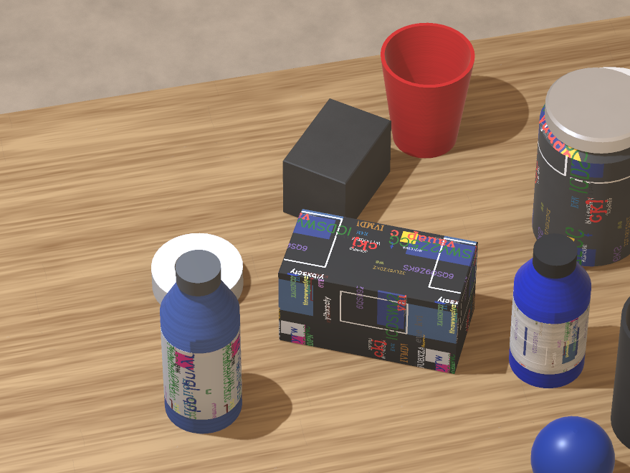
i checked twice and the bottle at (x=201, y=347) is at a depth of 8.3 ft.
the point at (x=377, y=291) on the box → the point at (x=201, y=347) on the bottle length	0.6 ft
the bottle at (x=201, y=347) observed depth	8.3 ft
